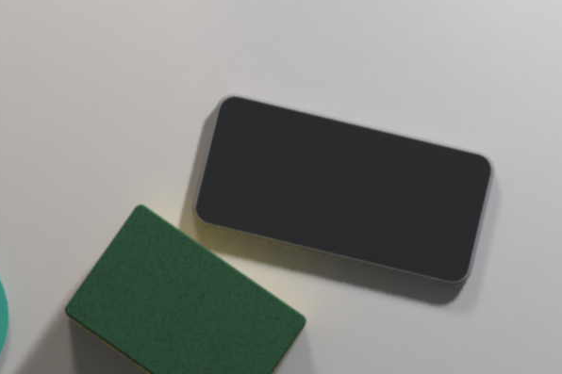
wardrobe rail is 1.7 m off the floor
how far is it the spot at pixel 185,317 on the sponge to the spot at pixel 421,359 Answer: 0.13 m
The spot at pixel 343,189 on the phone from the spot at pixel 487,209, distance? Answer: 0.08 m
